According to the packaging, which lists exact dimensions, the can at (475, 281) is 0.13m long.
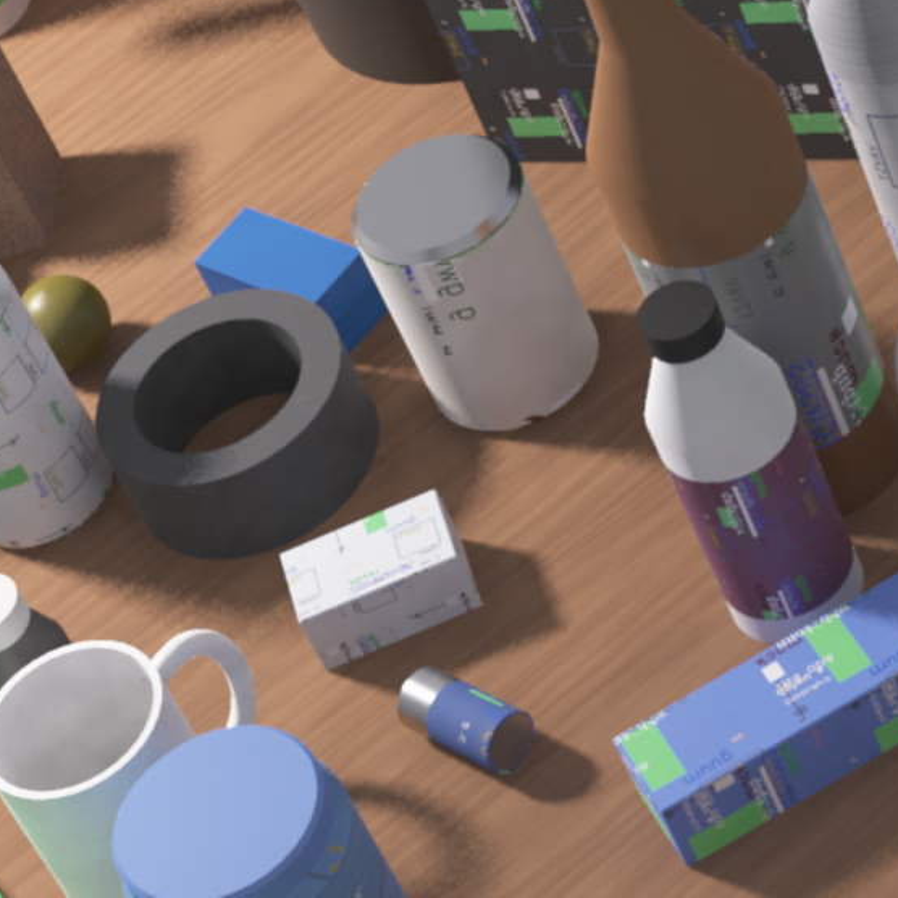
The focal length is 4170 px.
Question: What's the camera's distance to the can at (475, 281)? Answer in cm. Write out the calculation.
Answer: Actual size = 13.0 cm (as stated)
Opposite edges: (410, 146), (544, 419)
Apparent size = sqrt((544 - 410)^2 + (419 - 146)^2) = 304 px
Depth = focal length * actual size / apparent size = 4170 * 13.0 / 304 = 178.3 cm
